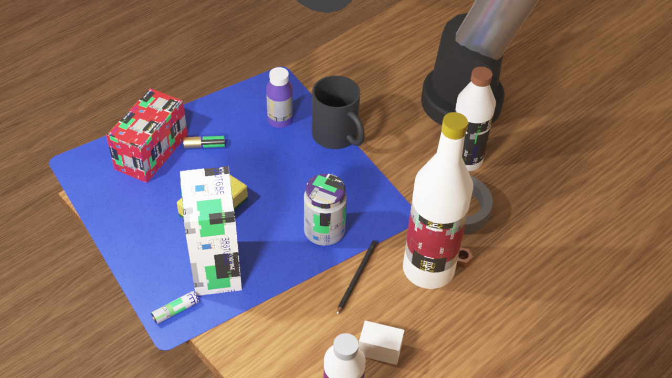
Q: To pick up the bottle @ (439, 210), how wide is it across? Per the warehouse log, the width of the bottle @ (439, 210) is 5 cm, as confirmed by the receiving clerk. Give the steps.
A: Actual size = 5.0 cm (your figure)
There's nothing to calculate: the width is 5.0 cm.
